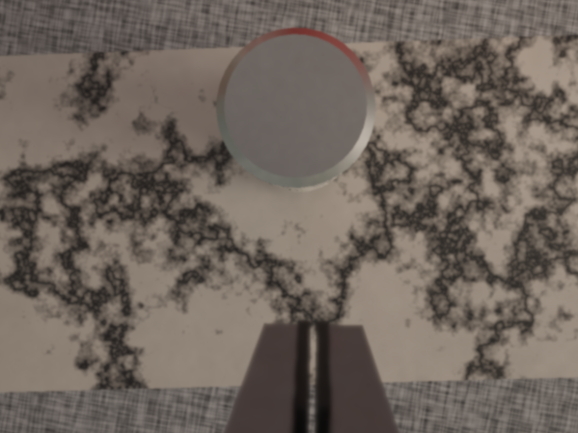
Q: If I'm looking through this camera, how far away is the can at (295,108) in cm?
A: around 21 centimeters
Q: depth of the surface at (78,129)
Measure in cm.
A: around 33.7 centimeters
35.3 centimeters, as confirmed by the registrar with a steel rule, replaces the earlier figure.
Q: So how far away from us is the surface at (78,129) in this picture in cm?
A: 35.3 centimeters
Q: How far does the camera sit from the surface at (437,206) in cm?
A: around 34.6 centimeters
